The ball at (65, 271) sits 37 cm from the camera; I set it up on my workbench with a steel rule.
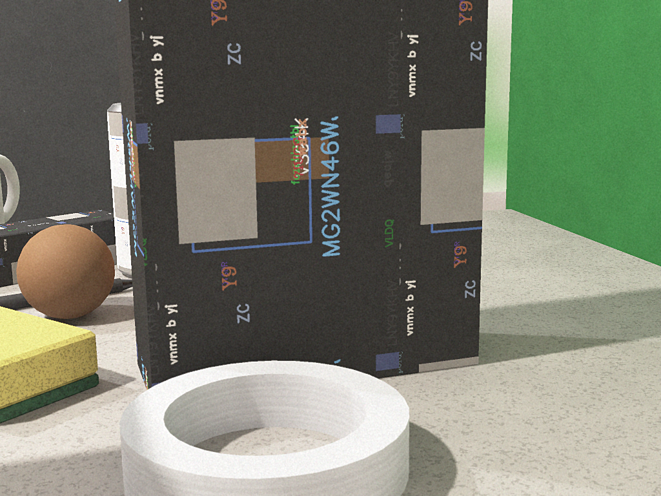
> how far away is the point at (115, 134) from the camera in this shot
~44.5 cm.
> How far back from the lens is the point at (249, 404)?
~27.2 cm.
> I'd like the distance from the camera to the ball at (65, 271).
37 cm.
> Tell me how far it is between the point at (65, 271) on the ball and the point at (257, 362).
~12.9 cm.
